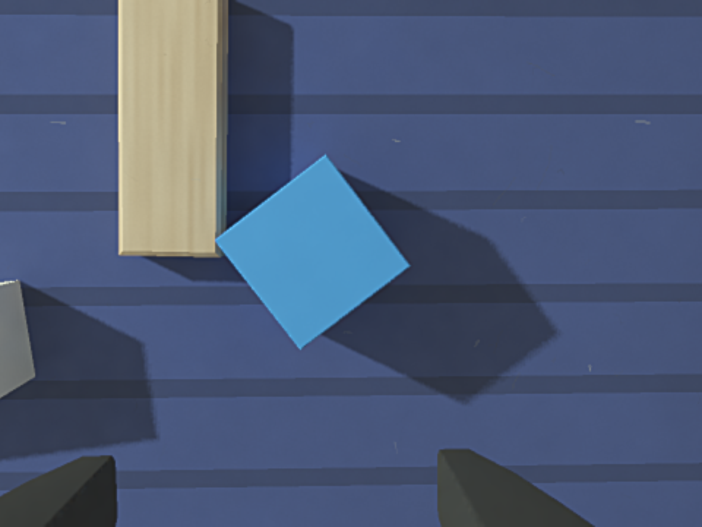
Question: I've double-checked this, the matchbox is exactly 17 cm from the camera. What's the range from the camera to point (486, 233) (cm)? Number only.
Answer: 22.9

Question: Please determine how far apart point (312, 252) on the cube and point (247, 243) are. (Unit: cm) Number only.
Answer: 1.8

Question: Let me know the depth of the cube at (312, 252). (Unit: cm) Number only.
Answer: 18.8

